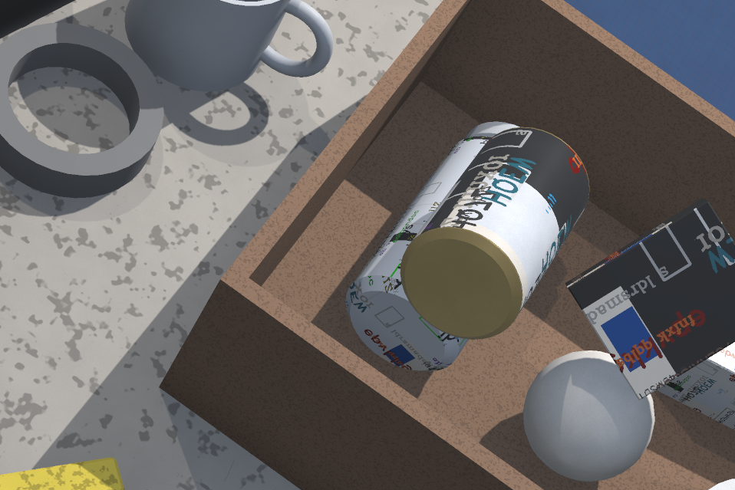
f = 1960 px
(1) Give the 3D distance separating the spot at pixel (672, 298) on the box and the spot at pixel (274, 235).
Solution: 0.219m
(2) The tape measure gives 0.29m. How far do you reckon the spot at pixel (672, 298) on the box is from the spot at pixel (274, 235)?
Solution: 0.29m
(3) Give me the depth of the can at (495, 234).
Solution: 1.304m
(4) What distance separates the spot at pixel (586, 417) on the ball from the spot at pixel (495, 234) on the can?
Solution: 0.185m
